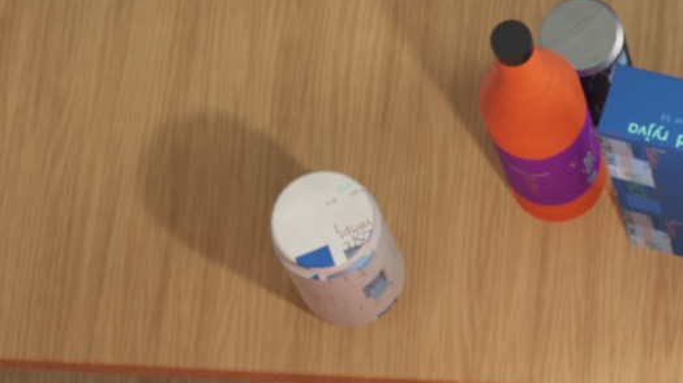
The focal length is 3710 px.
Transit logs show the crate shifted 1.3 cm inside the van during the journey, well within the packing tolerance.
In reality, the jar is 8 cm wide.
